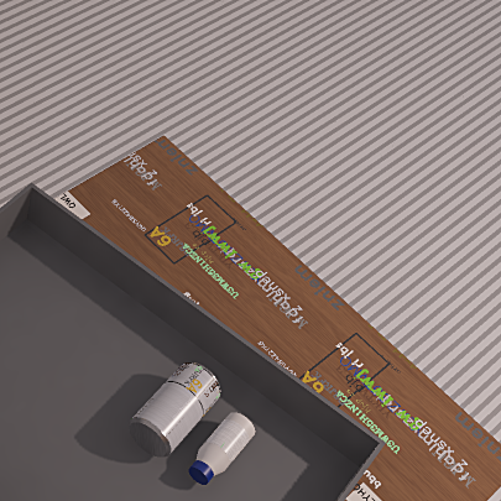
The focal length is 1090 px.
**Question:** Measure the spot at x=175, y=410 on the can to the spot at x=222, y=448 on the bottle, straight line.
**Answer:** around 0.08m

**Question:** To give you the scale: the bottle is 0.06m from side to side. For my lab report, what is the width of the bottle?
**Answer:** 0.06m

